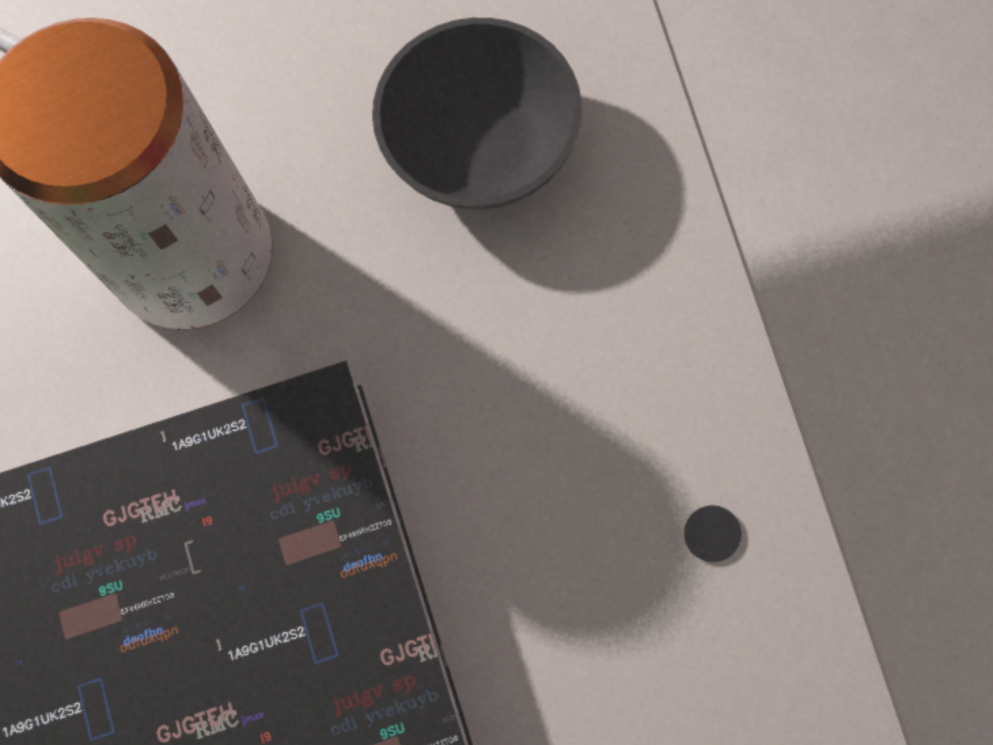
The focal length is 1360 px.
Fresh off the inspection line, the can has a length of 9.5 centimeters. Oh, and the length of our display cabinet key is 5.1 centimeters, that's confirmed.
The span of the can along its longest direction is 9.5 centimeters.
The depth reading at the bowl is 41.5 centimeters.
